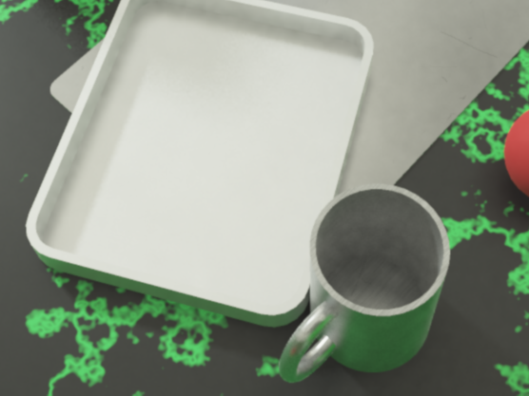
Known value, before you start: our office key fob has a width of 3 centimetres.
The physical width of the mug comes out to 6 centimetres.
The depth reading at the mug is 62 centimetres.
